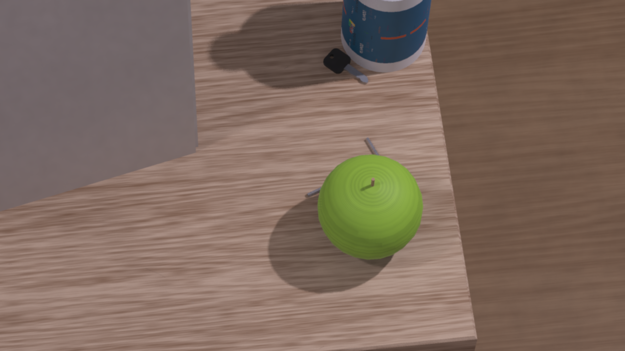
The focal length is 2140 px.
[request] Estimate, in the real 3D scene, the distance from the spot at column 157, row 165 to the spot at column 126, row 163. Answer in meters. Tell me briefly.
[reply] 0.03 m
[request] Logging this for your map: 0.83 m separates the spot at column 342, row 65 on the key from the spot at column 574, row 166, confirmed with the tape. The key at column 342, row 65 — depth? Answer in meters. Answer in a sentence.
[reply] It's 1.69 m away.
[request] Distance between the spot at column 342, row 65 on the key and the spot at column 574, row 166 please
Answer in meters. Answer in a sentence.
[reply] It comes to 0.83 m.
